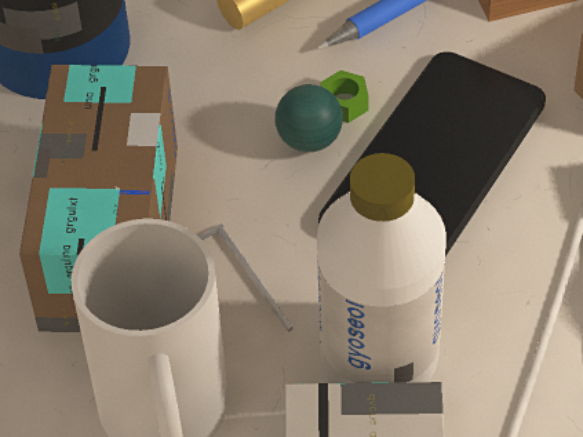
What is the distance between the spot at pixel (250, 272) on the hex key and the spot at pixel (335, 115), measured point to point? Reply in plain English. Straight-line distance, the spot at pixel (250, 272) on the hex key to the spot at pixel (335, 115): 104 mm.
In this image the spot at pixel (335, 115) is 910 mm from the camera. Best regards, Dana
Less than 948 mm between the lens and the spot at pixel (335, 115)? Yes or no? yes
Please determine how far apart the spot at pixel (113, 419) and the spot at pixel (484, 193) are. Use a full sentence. A string stretched from the spot at pixel (113, 419) to the spot at pixel (484, 193) would measure 226 mm.
